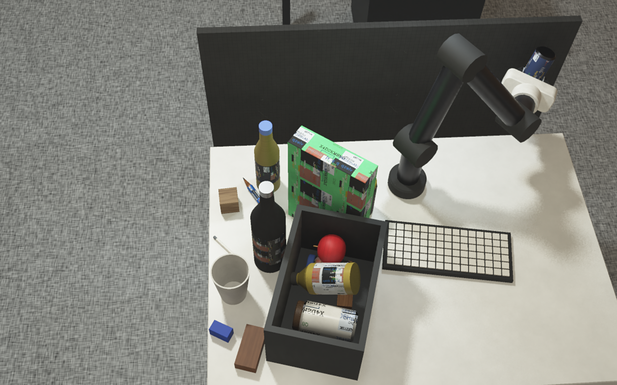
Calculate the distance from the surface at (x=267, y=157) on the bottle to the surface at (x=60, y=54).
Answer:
6 ft.
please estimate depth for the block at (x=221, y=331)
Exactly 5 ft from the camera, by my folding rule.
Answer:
5 ft.
